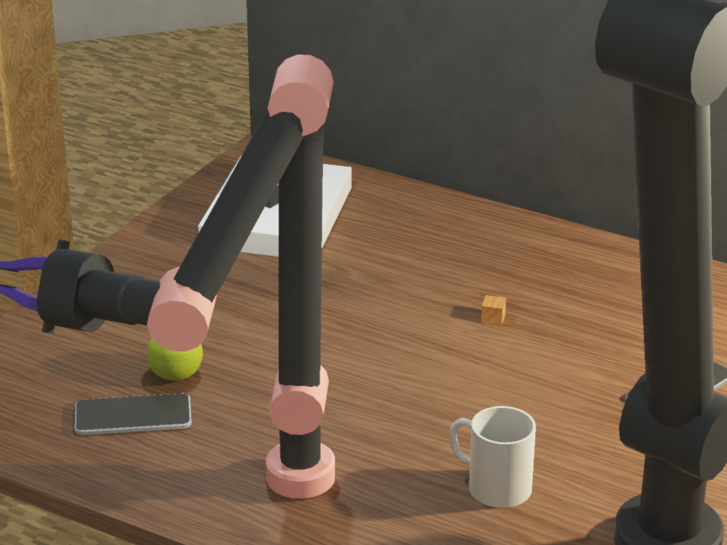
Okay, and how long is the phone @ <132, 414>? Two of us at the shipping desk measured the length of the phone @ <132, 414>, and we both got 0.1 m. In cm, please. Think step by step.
Physical size ≈ 10.0 cm (from the question)
Answer: 10.0 cm
